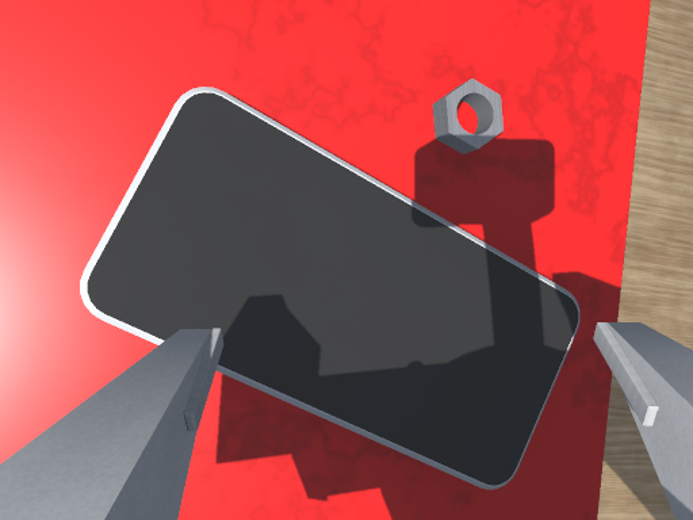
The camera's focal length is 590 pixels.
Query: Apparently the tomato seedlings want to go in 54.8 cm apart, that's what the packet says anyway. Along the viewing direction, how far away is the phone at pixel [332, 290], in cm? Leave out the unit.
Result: 17.3
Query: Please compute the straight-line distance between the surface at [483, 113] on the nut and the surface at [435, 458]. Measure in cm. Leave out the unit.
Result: 11.1
